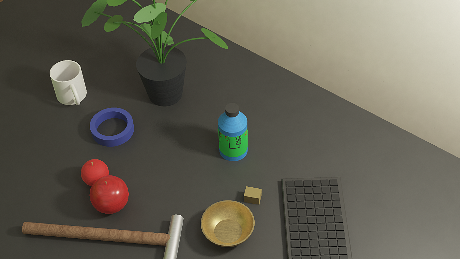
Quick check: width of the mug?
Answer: Width-wise, the mug comes in at 0.07 m.
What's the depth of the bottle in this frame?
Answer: Along the camera's viewing axis, the bottle is 1.57 m out.
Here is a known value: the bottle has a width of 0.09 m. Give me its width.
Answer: In reality, the bottle is 0.09 m wide.
